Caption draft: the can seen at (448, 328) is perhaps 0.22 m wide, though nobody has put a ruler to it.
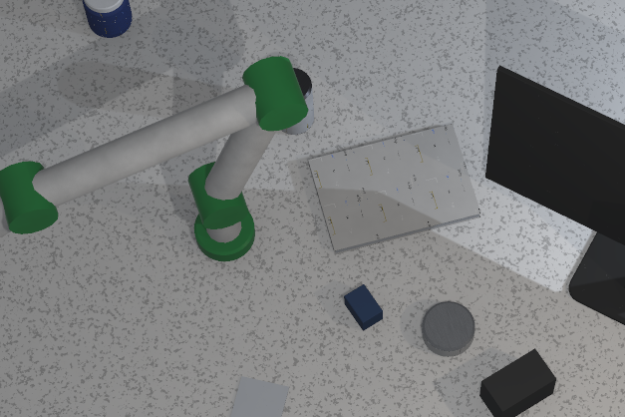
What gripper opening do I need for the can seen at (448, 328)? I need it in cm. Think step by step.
Distance from the camera ~ 323.0 cm
Edges: (422, 329), (474, 329)
Size in the image = 474 - 422 = 52 px
Focal length ~ 2020 px
Physical size = distance from the camera * size in the image / focal length = 323.0 * 52 / 2020 = 8.3 cm
